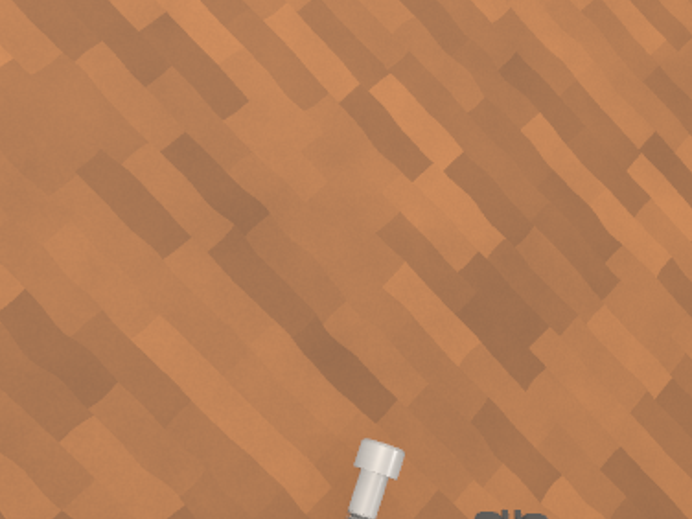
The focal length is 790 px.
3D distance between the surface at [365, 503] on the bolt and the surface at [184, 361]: 61 millimeters
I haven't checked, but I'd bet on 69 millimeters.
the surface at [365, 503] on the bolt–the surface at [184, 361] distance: 61 millimeters
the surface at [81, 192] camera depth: 218 millimeters
